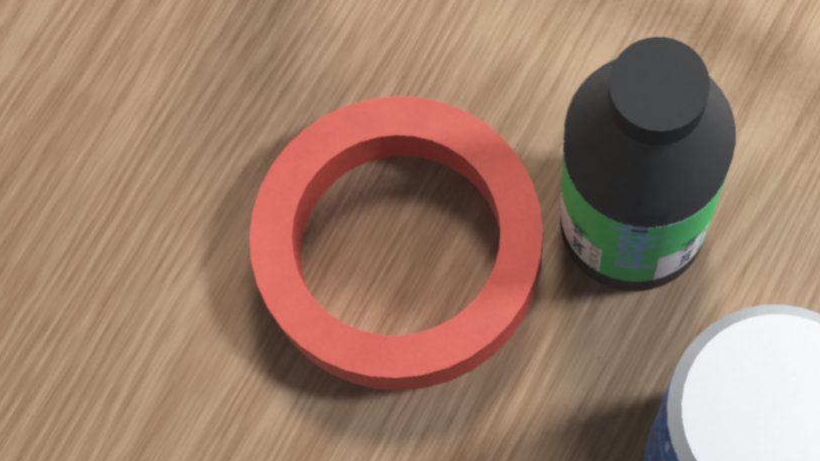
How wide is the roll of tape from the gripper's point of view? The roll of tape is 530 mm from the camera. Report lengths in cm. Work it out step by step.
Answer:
Distance from the camera ≈ 53.0 cm (from the question)
Edges: (251, 243), (541, 243)
Span in the image = 541 − 251 = 290 px
Focal length ≈ 1680 px
Real span = distance from the camera × span in the image ÷ focal length = 53.0 × 290 ÷ 1680 = 9.1 cm
